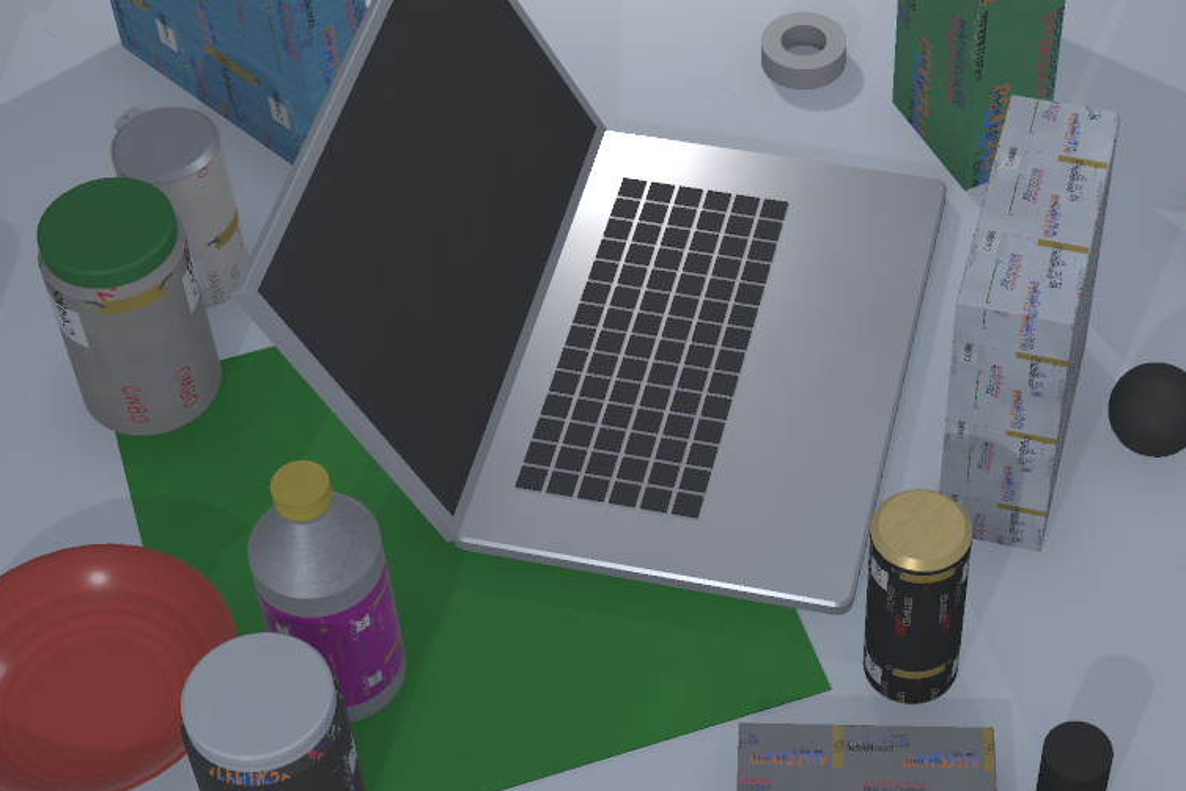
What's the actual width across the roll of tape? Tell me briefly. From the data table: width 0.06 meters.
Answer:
0.06 meters, going by the figure you gave.
